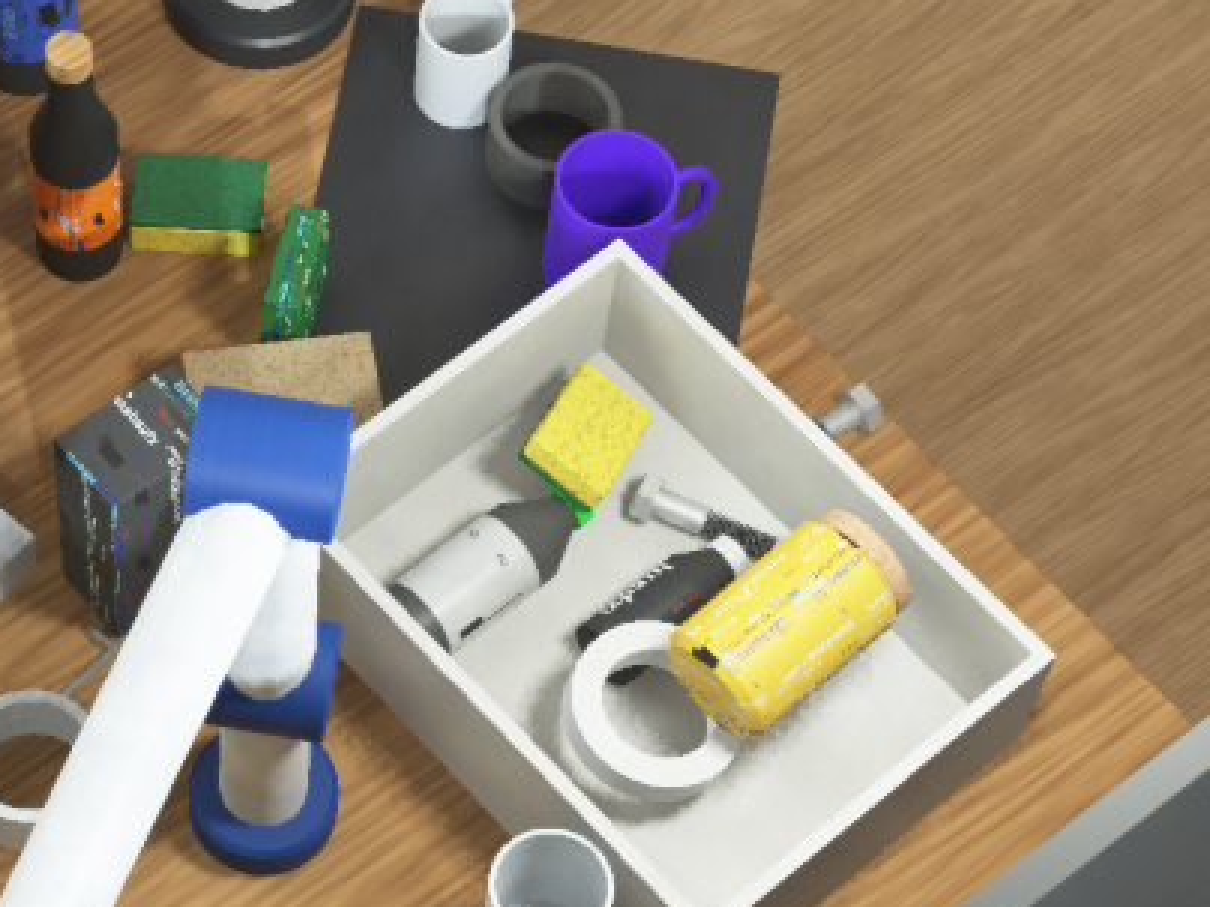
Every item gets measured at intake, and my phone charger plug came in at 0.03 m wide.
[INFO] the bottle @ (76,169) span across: 0.06 m
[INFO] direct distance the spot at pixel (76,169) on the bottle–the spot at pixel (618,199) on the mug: 0.39 m
